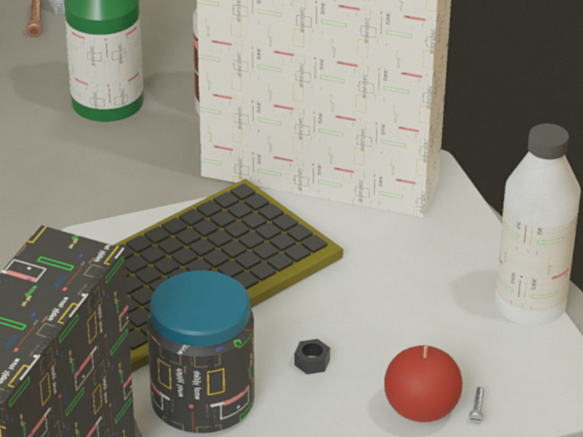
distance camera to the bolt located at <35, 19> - 1.93 m
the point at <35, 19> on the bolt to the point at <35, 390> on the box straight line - 0.77 m
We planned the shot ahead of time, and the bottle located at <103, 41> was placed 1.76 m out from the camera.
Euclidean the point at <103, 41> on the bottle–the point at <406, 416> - 0.49 m
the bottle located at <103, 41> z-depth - 1.76 m
